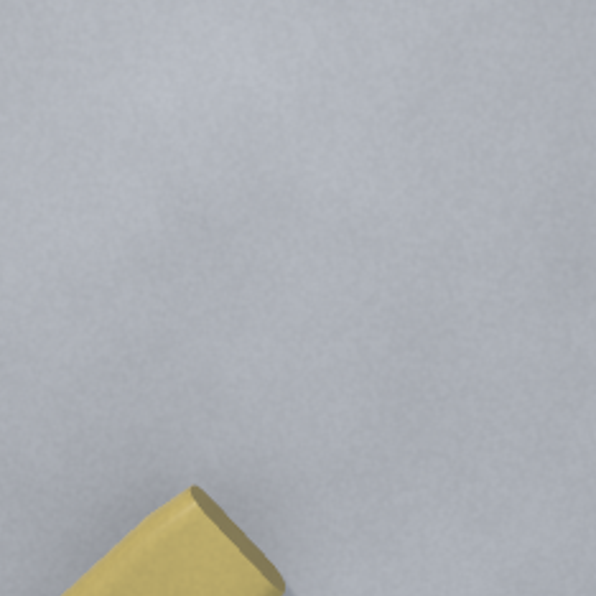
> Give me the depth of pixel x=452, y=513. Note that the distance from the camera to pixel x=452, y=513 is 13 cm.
13 cm.
